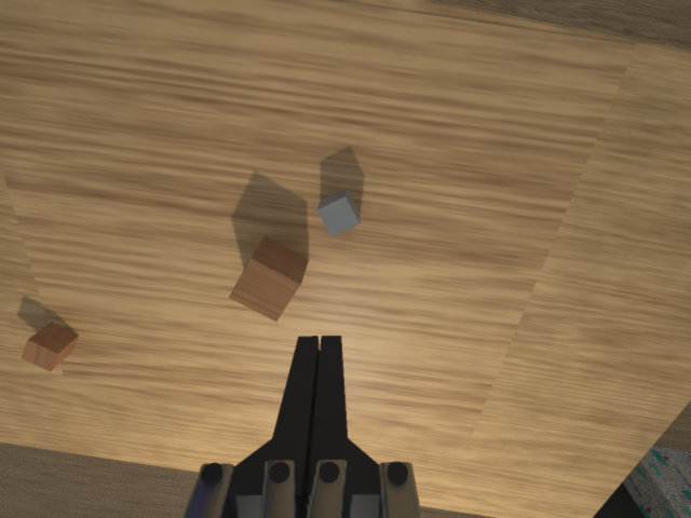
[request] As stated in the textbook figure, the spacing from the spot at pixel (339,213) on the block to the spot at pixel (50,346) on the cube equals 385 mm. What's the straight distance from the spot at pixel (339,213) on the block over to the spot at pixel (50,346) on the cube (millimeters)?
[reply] 385 mm
